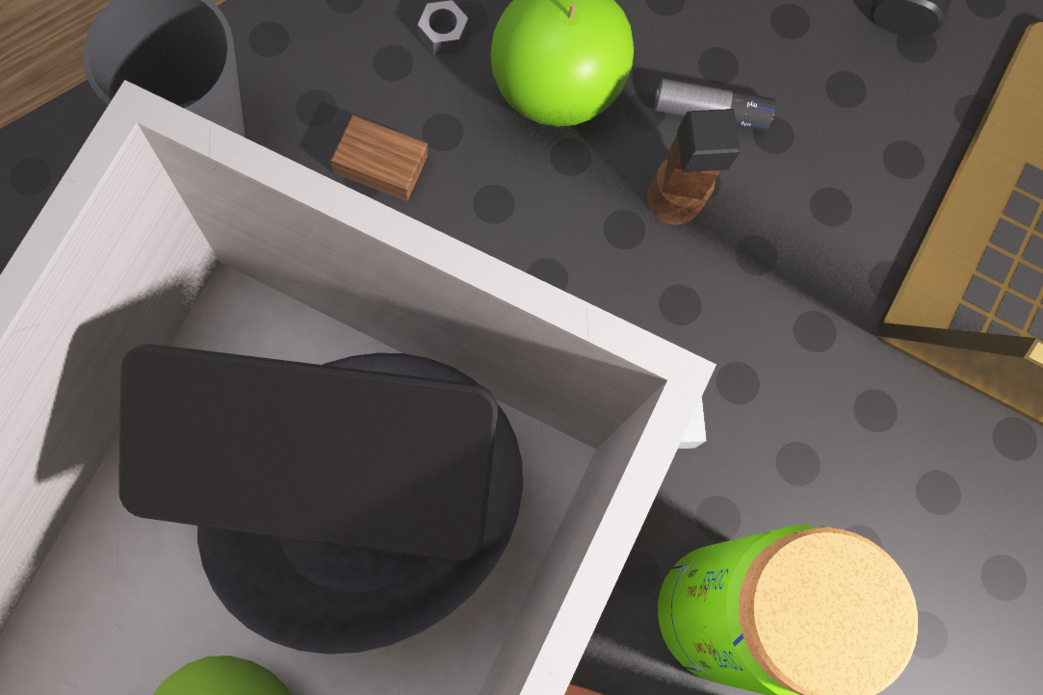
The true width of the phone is 7.7 cm.
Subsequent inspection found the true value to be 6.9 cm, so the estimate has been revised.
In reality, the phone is 6.9 cm wide.
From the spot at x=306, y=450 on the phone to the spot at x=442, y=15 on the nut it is 27.7 cm.
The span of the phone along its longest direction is 14.2 cm.
